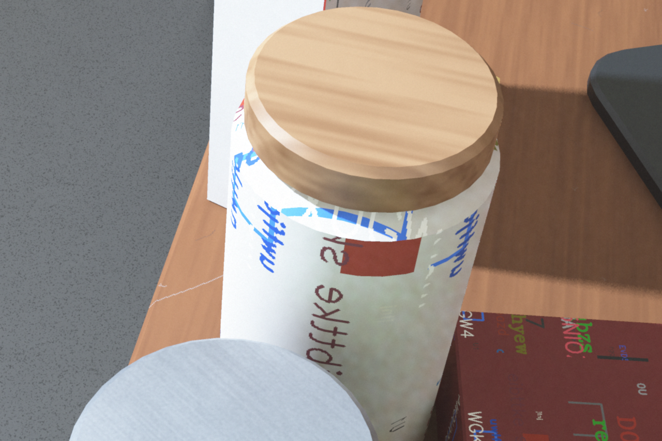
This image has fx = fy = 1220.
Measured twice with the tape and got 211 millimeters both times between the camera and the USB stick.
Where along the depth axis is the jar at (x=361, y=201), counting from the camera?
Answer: 282 millimeters
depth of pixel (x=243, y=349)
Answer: 294 millimeters
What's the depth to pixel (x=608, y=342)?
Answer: 383 millimeters
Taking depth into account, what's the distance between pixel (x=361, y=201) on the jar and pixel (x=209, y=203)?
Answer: 186 millimeters
